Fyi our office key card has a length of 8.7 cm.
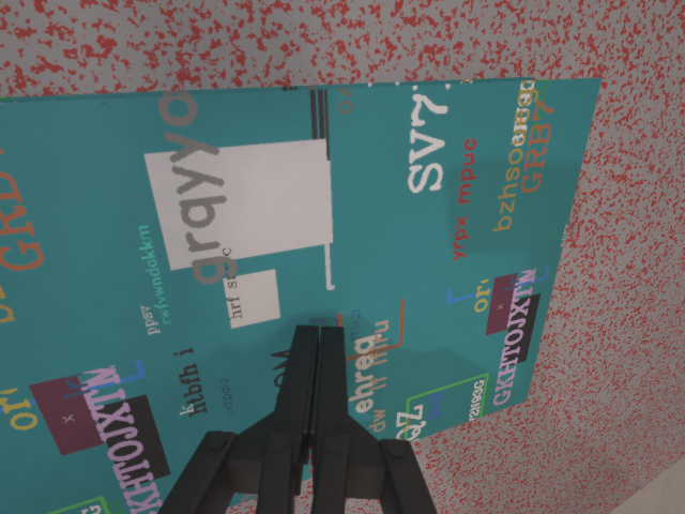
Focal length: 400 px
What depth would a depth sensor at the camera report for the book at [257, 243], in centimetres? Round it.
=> 13
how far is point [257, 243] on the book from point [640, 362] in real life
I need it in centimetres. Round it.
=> 34
